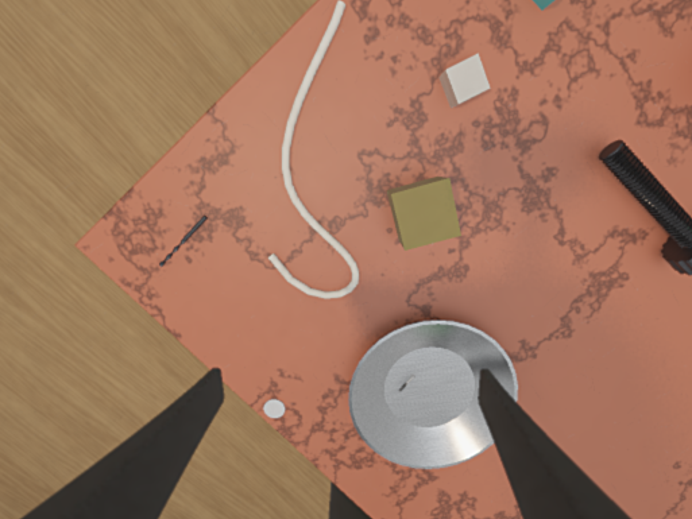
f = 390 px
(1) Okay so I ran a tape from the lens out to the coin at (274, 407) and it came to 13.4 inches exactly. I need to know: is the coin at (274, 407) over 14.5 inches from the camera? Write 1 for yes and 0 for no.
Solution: 0
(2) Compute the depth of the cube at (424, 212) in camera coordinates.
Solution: ~10.3 inches
